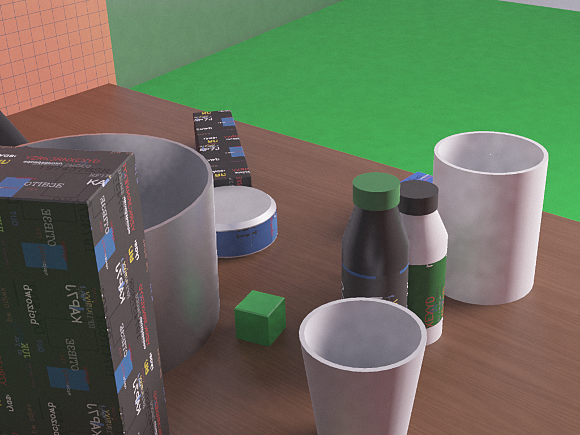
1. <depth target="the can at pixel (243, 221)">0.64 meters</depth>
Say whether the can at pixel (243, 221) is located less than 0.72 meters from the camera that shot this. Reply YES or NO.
YES
